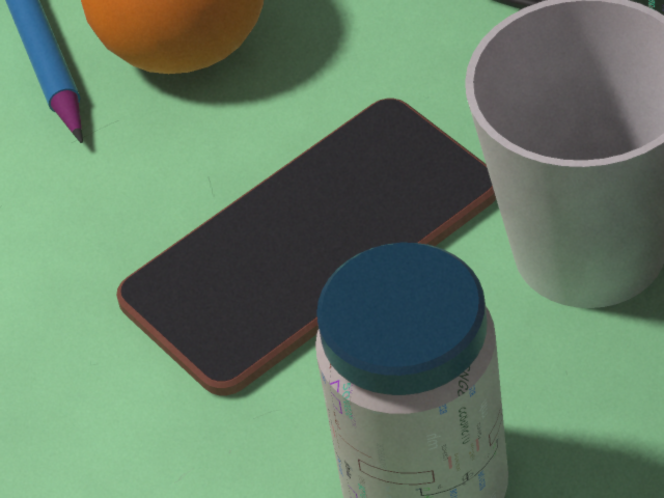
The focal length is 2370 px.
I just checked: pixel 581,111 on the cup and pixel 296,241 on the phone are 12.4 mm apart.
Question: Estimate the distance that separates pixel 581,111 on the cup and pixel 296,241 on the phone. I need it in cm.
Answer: It looks closer to 12.4 cm, so I'd double-check that 12.4 mm.

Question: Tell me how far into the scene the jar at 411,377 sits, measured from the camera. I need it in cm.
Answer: Approximately 77 cm.

